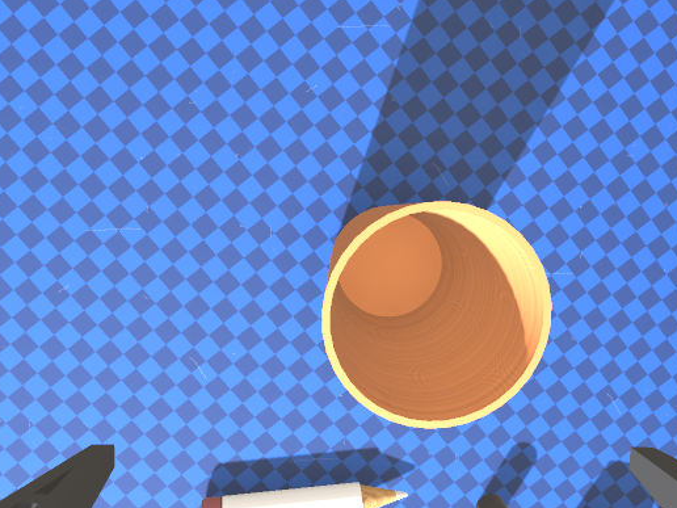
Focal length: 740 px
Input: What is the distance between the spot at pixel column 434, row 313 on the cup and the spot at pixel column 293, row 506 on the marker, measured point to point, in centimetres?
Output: 12.6 centimetres
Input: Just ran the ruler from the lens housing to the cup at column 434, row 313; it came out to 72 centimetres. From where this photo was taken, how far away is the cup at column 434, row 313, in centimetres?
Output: 72 centimetres
